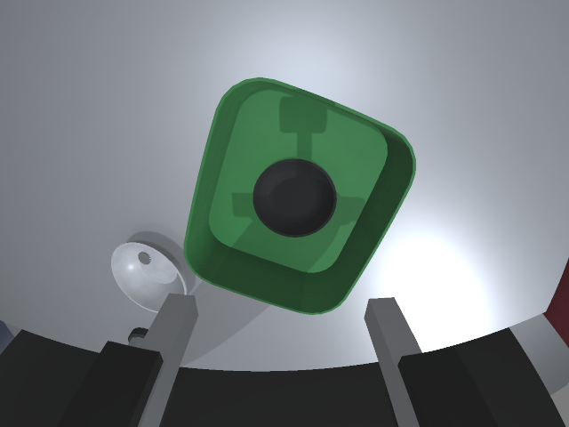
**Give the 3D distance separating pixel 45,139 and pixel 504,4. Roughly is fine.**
Roughly 67 centimeters.

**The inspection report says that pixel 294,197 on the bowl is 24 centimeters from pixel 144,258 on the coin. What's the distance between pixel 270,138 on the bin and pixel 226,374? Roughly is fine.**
Roughly 64 centimeters.

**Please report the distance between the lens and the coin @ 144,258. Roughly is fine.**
Roughly 36 centimeters.

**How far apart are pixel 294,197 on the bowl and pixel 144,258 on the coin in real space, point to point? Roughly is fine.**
24 centimeters.

